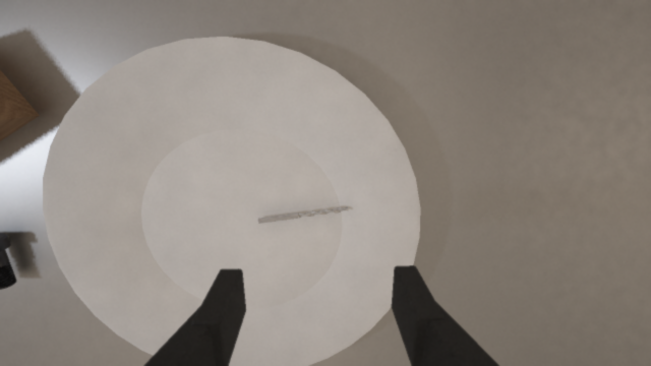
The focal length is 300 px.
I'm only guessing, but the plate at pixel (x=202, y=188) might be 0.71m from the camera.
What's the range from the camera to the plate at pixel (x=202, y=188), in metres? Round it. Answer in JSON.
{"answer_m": 0.2}

